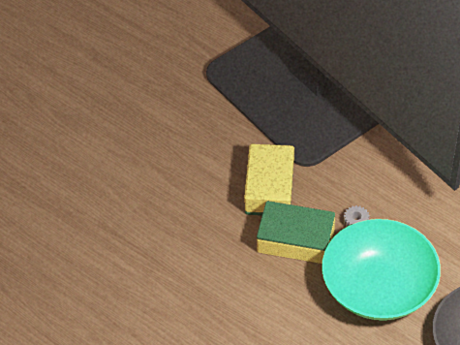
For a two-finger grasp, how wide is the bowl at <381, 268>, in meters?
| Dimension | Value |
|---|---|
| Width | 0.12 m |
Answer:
0.12 m.
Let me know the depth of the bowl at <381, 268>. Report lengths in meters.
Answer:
1.43 m.
